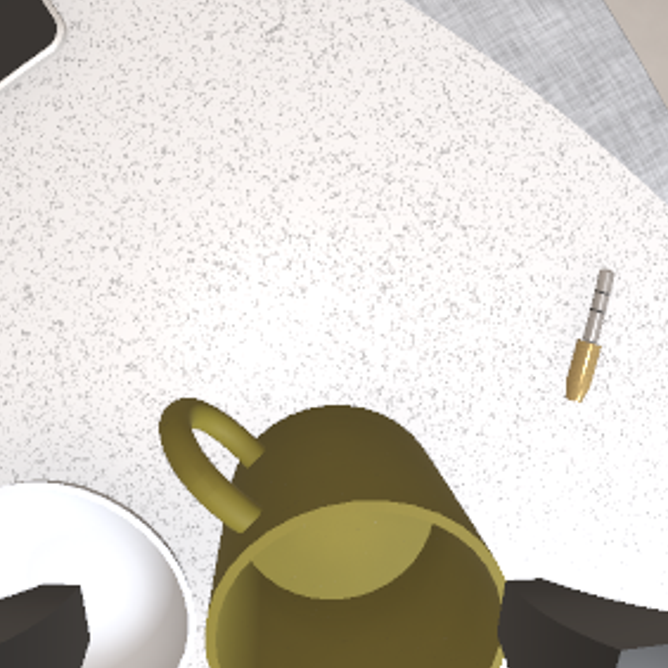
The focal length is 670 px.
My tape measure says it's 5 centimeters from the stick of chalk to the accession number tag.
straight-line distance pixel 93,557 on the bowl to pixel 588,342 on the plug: 22 centimeters.
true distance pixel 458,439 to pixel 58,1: 23 centimeters.
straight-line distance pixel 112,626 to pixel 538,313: 22 centimeters.
